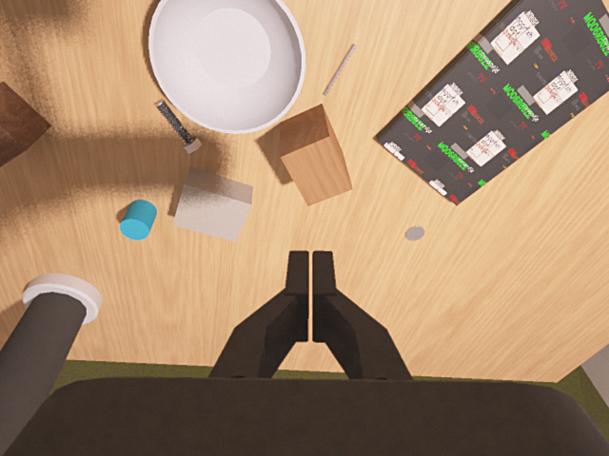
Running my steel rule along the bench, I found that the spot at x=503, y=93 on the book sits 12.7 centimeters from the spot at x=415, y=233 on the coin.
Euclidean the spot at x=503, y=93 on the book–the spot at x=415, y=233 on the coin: 12.7 centimeters
